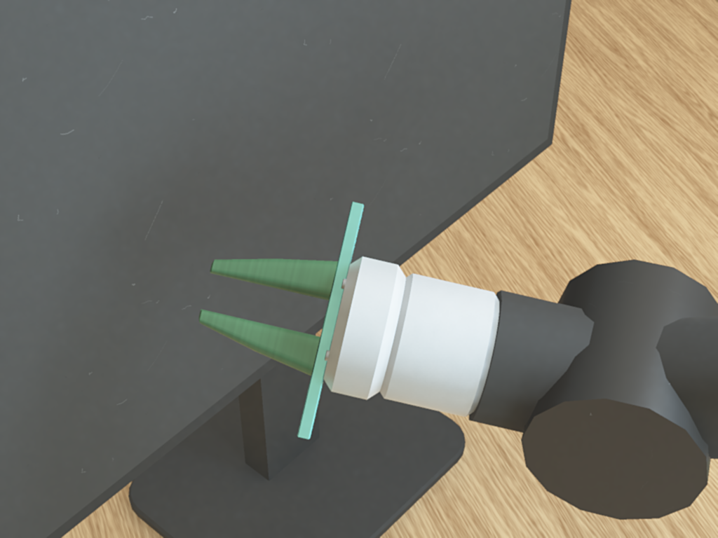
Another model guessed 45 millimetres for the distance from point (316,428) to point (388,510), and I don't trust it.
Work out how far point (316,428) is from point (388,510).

My estimate is 85 millimetres.

